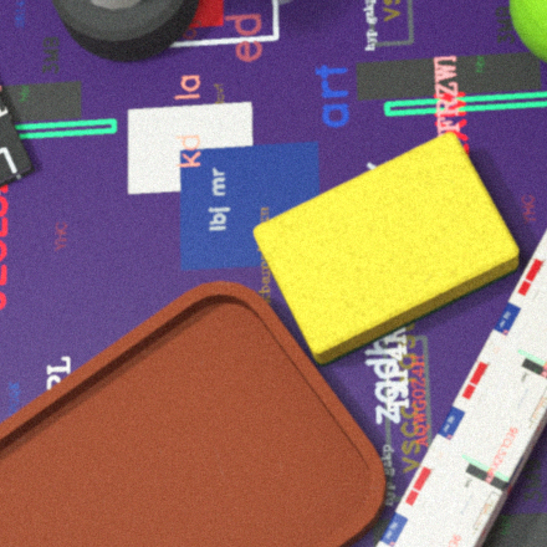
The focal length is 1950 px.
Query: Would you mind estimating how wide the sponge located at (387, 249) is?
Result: Approximately 3 in.
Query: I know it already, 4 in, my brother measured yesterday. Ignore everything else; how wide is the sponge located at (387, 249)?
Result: From what you told me, 4 in.
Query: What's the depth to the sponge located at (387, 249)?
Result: The camera is 50 in from the sponge located at (387, 249).
